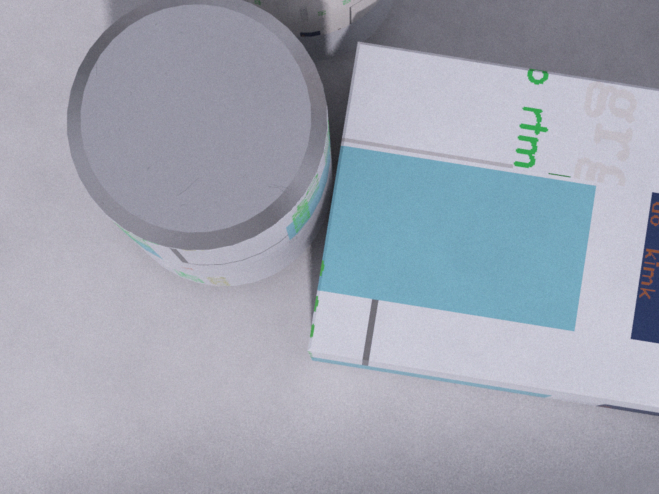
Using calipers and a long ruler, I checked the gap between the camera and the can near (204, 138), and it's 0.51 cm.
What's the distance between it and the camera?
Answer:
About 0.51 metres, going by the photo. Is 0.51 cm a typo?
